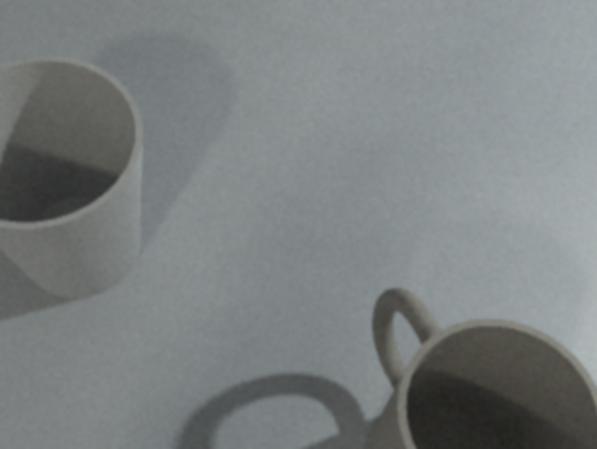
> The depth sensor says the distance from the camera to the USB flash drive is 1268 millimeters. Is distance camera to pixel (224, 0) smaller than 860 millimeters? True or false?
true
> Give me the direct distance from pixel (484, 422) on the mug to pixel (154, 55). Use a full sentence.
A string stretched from pixel (484, 422) on the mug to pixel (154, 55) would measure 291 millimeters.
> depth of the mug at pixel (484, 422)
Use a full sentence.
In camera coordinates, the mug at pixel (484, 422) has a depth of 370 millimeters.
